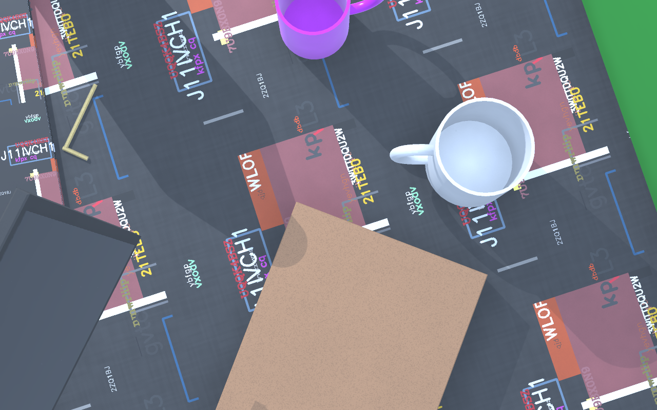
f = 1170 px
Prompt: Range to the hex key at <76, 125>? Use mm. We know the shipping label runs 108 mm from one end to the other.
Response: Roughly 1126 mm.

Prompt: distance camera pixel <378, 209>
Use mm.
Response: Roughly 1122 mm.

